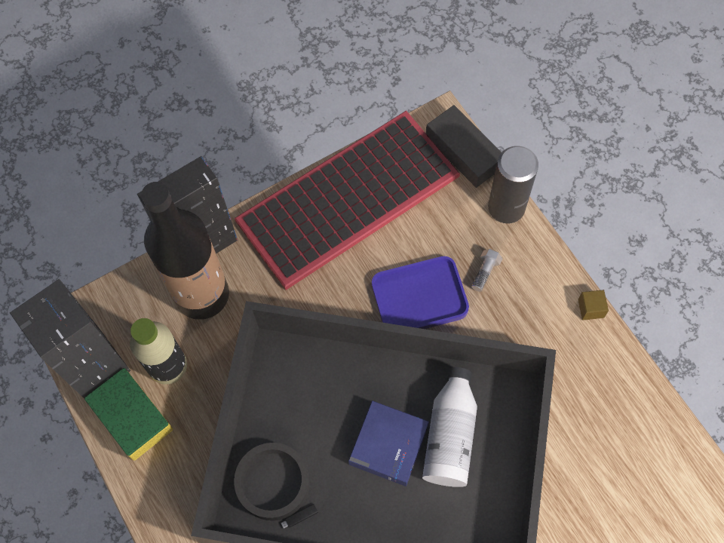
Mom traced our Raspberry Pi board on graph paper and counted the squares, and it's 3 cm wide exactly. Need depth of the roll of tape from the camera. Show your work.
True size ≈ 9.3 cm
Opposite edges: (238, 498), (305, 464)
Apparent size = sqrt((305 - 238)^2 + (498 - 464)^2) = 75 px
Focal length ≈ 980 px
Distance from the camera = focal length * true size / apparent size = 980 * 9.3 / 75 = 121.5 cm
